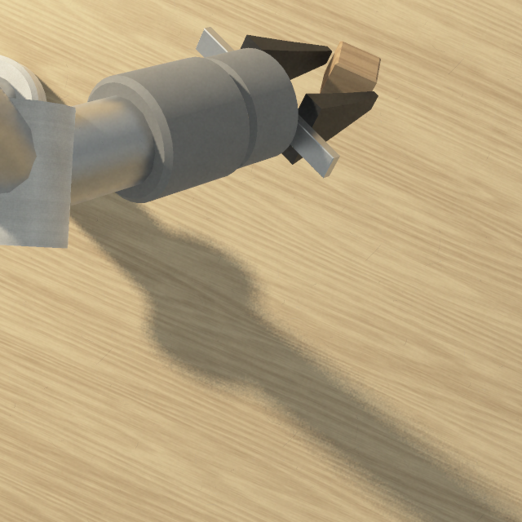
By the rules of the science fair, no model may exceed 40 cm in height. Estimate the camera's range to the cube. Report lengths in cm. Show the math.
Actual size ~ 2.9 cm
Edge pixels: (327, 66), (376, 78)
Size in pixels = sqrt((376 - 327)**2 + (78 - 66)**2) = 50 px
Focal length ~ 1380 px
Depth = focal length * actual size / size in pixels = 1380 * 2.9 / 50 = 80.0 cm
